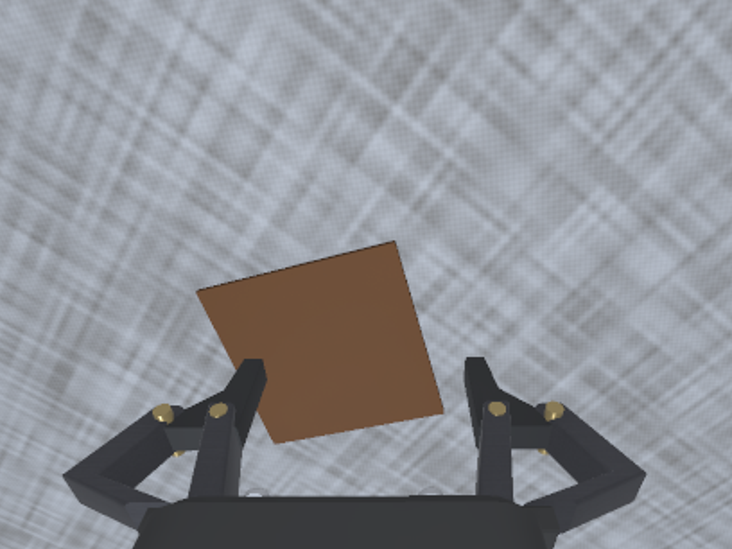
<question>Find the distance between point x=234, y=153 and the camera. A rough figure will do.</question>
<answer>15 centimetres</answer>
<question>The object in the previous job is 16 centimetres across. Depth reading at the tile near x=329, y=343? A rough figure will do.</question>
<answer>17 centimetres</answer>
